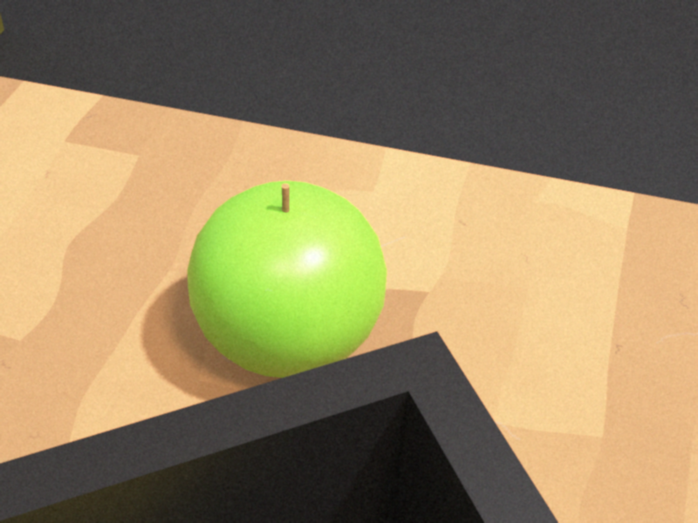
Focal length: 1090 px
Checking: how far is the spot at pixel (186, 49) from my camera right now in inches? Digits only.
63.8

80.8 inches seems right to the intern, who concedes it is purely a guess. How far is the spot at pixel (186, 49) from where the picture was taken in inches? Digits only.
63.8

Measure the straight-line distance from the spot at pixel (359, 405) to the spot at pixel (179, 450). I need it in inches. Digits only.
1.4

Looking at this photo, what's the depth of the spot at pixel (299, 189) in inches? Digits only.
14

